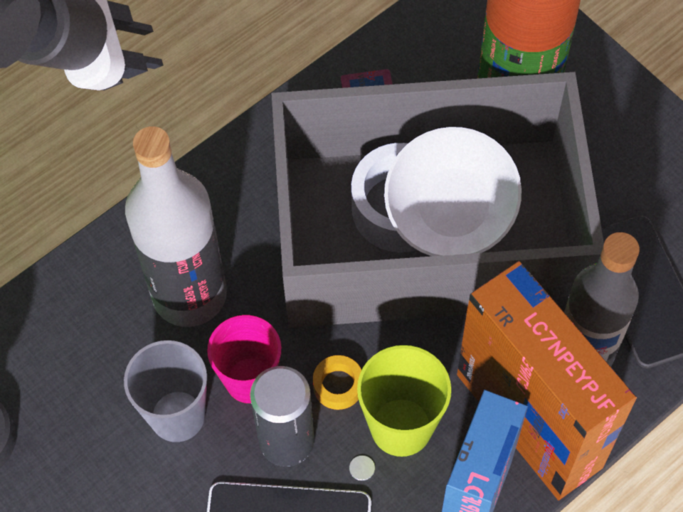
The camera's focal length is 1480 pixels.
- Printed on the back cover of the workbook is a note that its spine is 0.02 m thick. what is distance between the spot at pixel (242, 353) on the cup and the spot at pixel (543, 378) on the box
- About 0.34 m
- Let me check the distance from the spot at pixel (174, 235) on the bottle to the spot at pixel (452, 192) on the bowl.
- About 0.31 m
